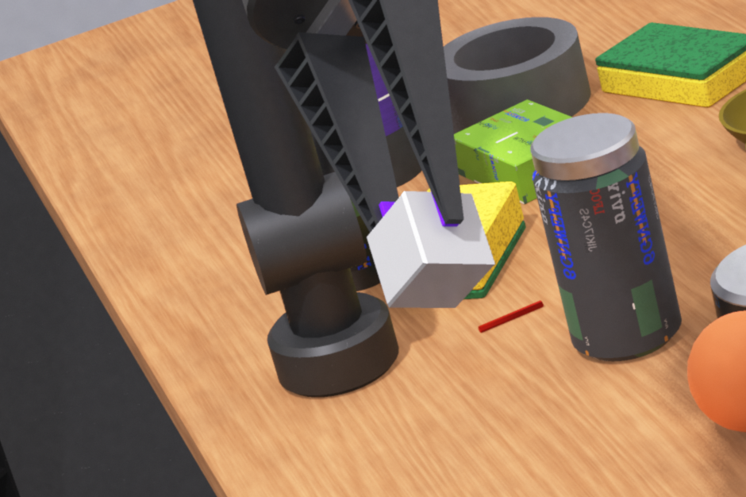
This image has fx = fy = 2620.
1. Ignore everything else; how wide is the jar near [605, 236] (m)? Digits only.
0.07
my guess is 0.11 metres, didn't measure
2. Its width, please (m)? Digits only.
0.07
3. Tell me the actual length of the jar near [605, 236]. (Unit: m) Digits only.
0.15
